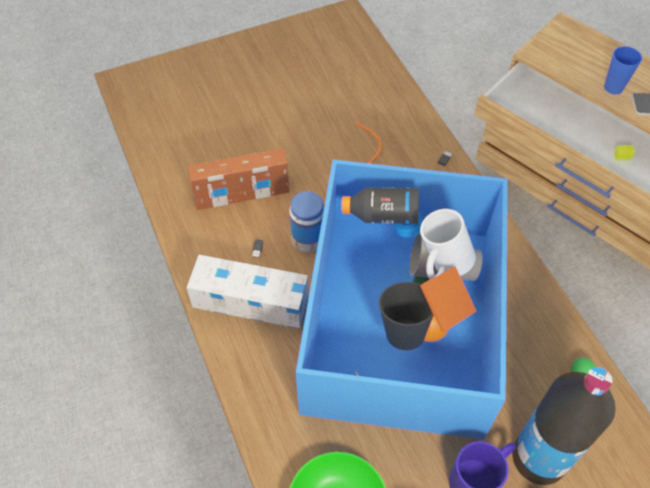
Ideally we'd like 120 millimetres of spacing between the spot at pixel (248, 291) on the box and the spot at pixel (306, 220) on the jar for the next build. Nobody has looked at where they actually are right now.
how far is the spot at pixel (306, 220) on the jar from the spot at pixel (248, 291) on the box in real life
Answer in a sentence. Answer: A string stretched from the spot at pixel (248, 291) on the box to the spot at pixel (306, 220) on the jar would measure 160 millimetres.
